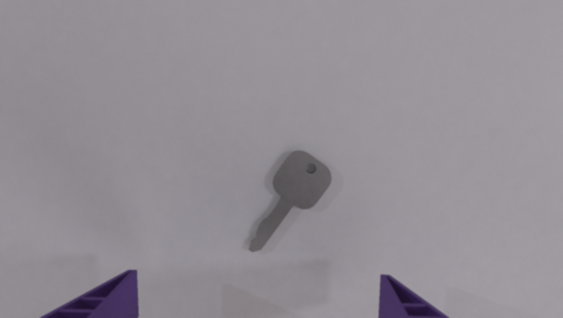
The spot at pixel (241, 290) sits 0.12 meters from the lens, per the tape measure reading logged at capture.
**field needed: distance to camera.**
0.12 meters

